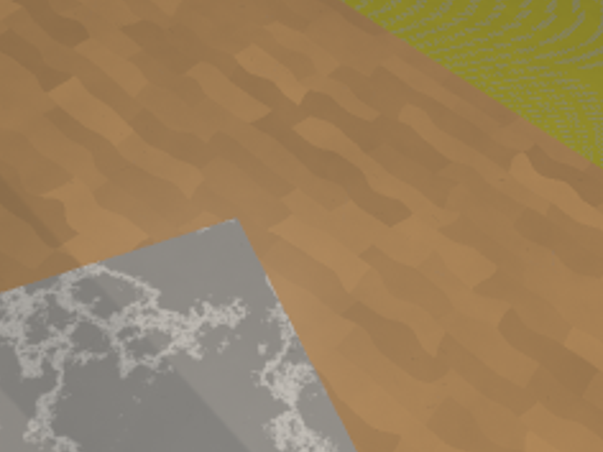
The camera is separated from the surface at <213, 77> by 47 centimeters.
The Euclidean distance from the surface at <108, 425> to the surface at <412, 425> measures 15 centimeters.
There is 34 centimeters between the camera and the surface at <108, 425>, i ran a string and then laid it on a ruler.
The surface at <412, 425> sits 35 centimeters from the camera.
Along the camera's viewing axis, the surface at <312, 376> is 36 centimeters out.
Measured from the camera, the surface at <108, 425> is 34 centimeters away.
